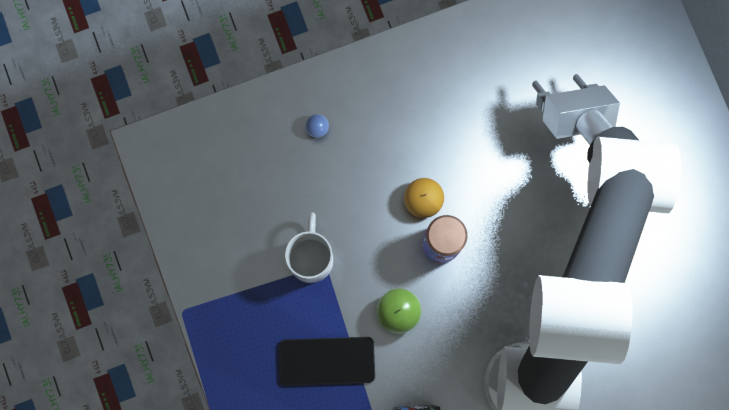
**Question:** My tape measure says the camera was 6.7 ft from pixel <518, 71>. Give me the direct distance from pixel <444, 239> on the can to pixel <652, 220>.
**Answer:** Roughly 1.3 ft

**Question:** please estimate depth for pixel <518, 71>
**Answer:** 6.7 ft

